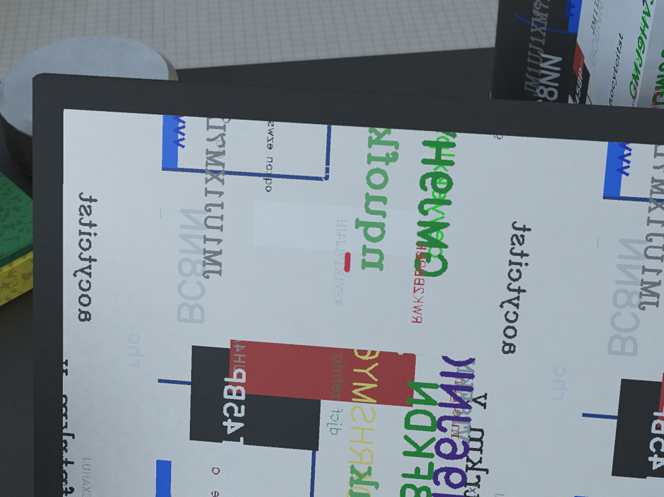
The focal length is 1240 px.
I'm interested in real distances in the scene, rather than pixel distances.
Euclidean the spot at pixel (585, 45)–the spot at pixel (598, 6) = 0.8 in.
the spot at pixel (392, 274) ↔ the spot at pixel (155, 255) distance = 2.6 in.
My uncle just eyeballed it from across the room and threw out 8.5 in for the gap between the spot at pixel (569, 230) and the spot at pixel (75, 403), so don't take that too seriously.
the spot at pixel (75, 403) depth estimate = 14.2 in.
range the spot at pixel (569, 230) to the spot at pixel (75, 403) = 5.9 in.
